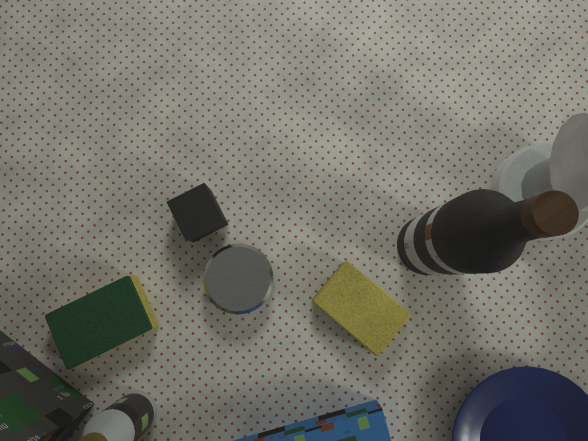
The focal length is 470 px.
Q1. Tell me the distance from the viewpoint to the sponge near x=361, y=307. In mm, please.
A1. 565 mm

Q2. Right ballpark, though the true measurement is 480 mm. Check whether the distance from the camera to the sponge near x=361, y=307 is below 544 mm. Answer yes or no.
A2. Yes

